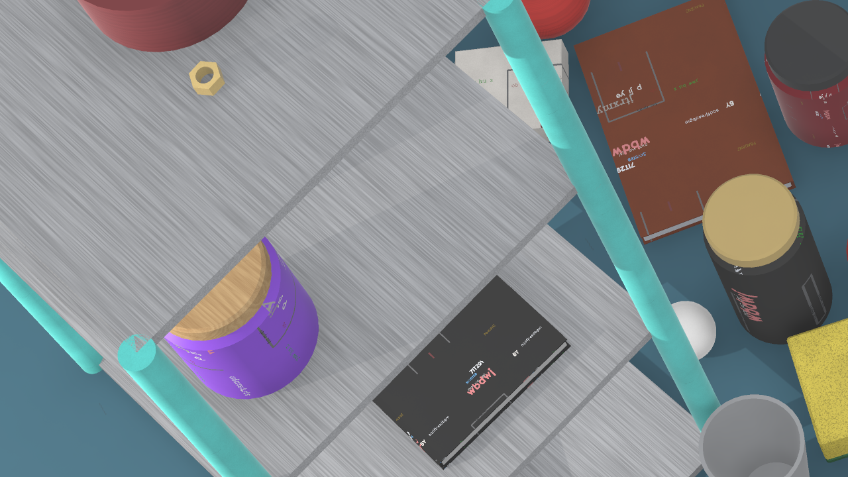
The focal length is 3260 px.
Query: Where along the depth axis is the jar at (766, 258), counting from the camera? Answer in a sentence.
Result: Along the camera's viewing axis, the jar at (766, 258) is 223 cm out.
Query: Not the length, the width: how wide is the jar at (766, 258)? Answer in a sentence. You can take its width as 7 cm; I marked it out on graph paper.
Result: The jar at (766, 258) measures 7 cm across.
